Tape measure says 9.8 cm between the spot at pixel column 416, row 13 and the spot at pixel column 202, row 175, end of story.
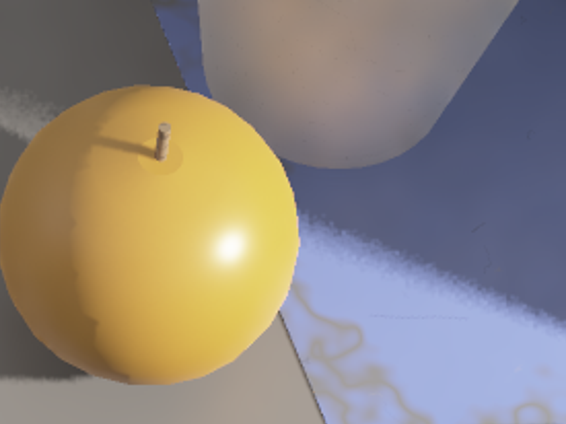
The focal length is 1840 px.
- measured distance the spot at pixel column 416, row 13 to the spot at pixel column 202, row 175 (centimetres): 9.8
